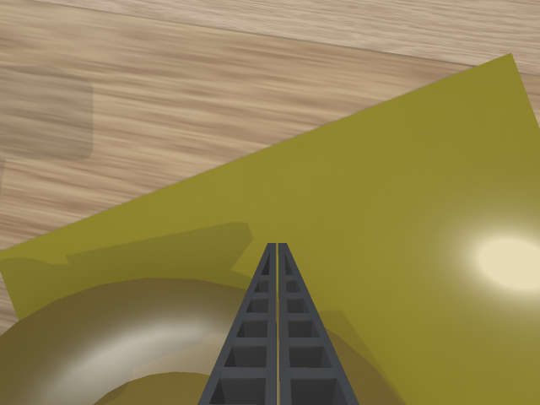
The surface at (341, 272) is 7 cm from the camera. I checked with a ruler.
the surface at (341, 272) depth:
7 cm.
